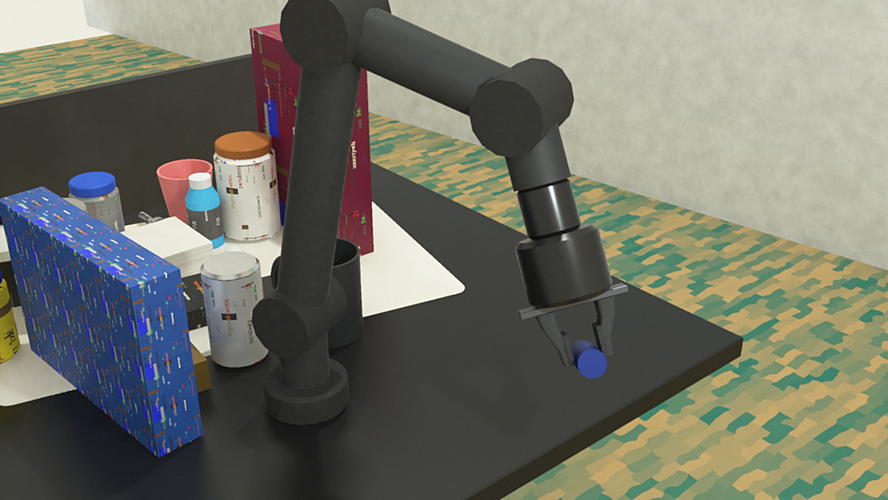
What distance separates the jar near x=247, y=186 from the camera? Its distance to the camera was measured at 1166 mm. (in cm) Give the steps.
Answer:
Depth = 116.6 cm (from the question)
Answer: 116.6 cm
